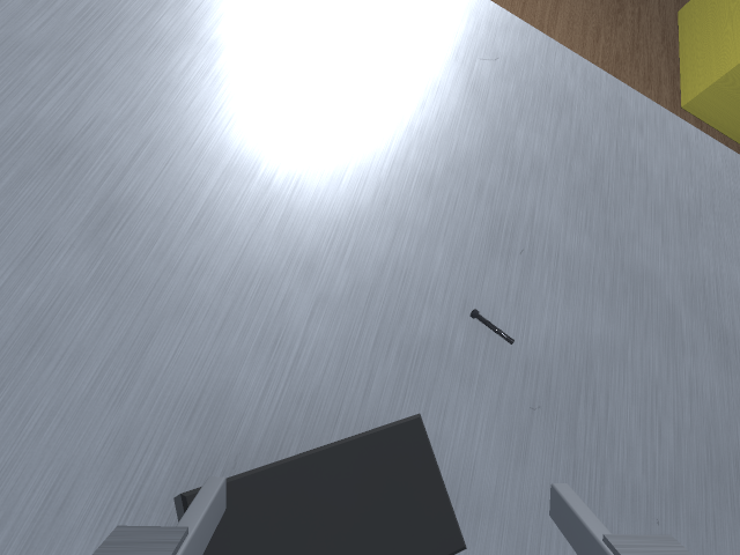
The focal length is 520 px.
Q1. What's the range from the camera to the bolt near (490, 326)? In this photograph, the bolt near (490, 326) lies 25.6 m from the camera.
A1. I think there's been a mix-up: it looks like 25.6 centimetres, not 25.6 m.

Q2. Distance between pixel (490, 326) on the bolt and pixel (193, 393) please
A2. 14.1 centimetres

